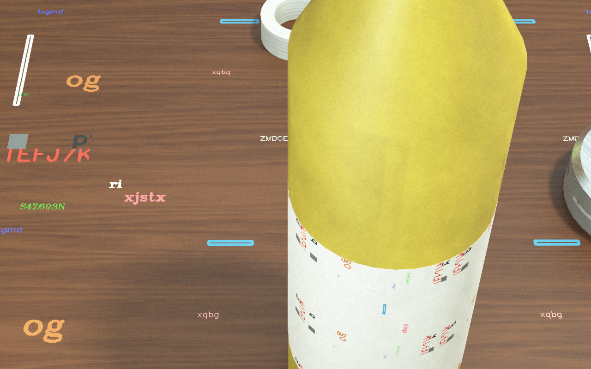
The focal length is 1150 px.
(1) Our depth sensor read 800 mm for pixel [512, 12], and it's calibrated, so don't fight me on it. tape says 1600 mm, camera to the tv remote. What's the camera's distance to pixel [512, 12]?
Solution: 800 mm
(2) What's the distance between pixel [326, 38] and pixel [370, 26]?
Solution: 21 mm
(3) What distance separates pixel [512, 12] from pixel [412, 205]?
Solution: 404 mm
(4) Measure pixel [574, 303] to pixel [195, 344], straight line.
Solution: 214 mm
